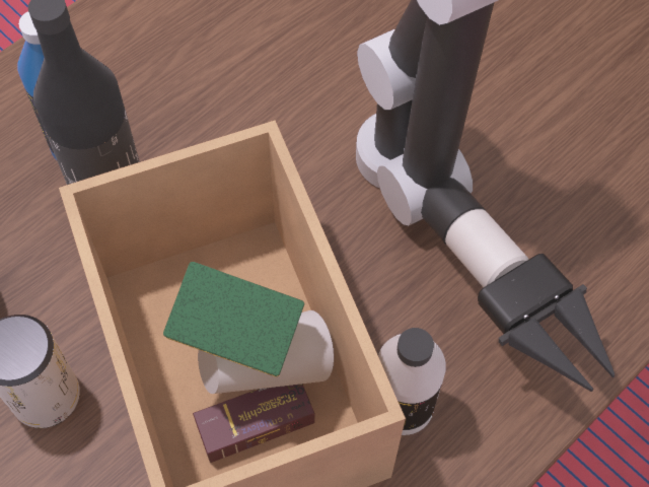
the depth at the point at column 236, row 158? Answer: approximately 95.8 cm
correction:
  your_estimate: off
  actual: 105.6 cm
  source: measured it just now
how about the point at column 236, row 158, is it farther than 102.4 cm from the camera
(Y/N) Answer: Y
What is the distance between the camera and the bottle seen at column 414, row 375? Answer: approximately 96.9 cm
